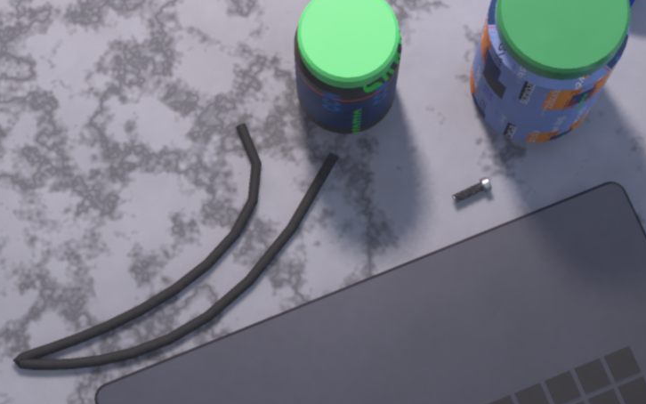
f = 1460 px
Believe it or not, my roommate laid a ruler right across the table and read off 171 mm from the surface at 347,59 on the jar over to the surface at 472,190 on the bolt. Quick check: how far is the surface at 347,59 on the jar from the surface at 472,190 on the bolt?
It comes to 171 mm.
